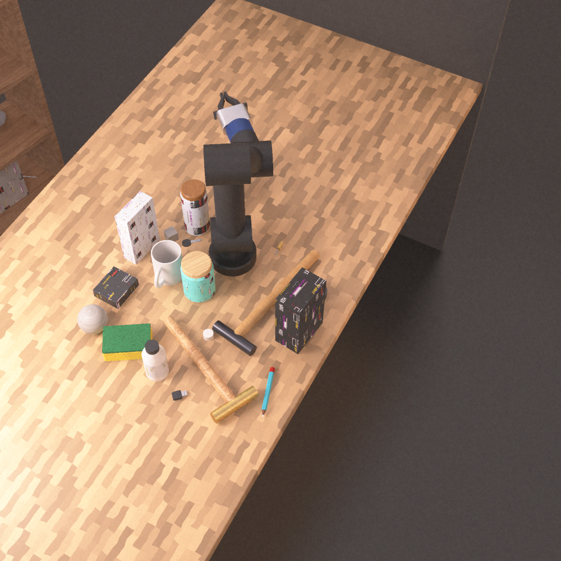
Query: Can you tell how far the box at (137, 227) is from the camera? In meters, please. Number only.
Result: 2.02
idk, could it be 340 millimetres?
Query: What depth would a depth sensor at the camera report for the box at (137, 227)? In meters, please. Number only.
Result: 2.02
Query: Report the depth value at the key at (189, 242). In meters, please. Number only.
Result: 2.14
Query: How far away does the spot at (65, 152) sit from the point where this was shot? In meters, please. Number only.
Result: 3.37
